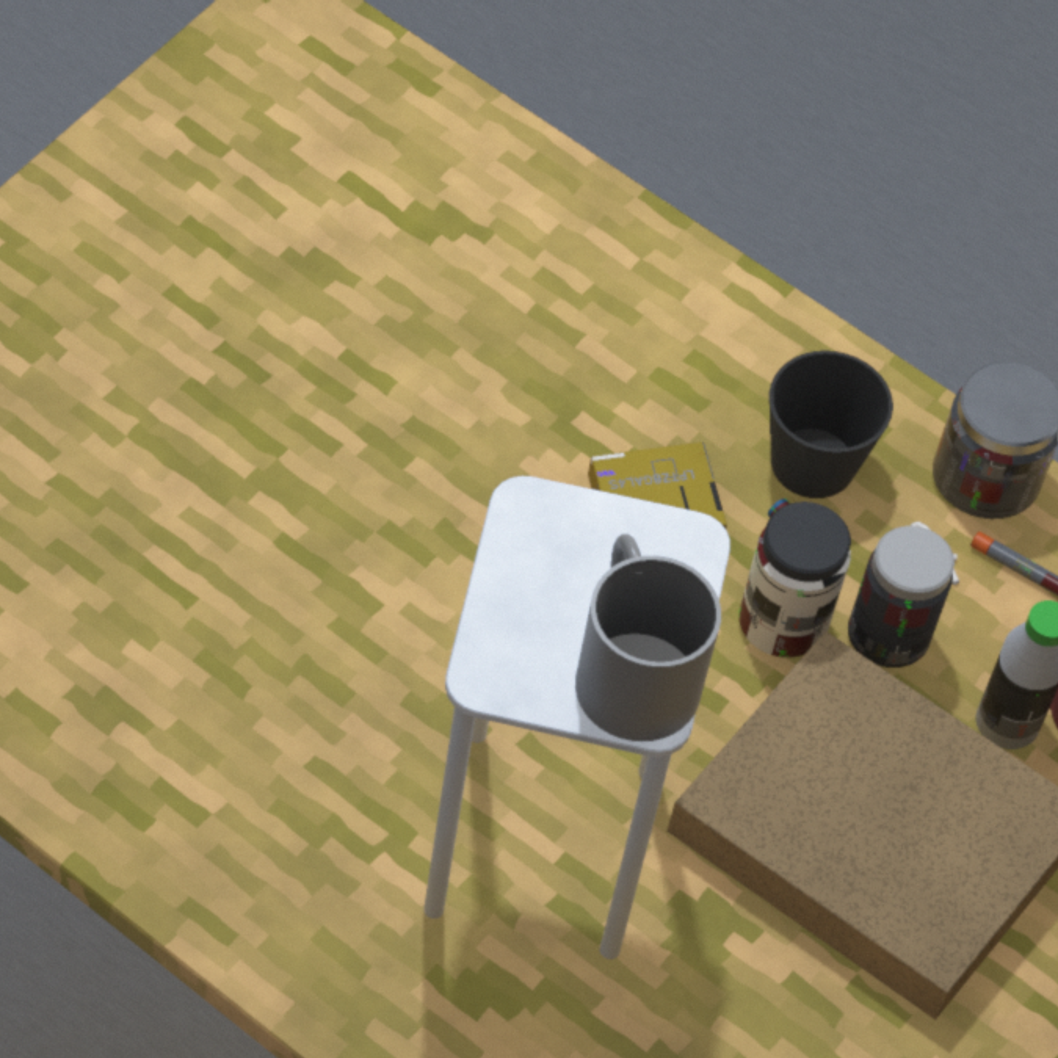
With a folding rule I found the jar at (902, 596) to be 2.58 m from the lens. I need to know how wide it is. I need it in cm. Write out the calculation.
Depth ≈ 258.0 cm (given)
Endpoints: (860, 583), (941, 609)
Size in pixels = √((941 - 860)² + (609 - 583)²) = 85 px
Focal length ≈ 3630 px
True size = depth · size in pixels / focal length = 258.0 · 85 / 3630 = 6.0 cm
